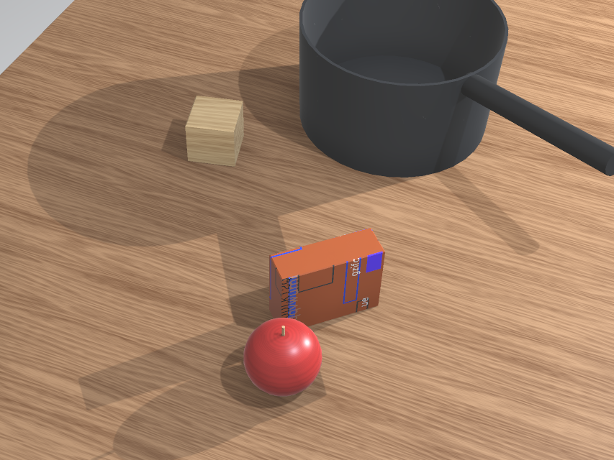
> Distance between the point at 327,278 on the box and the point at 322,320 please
0.054 m
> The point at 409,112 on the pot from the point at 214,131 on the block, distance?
0.184 m
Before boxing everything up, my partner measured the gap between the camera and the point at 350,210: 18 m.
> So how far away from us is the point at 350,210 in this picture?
18 m can't be right. It looks like about 0.915 m.
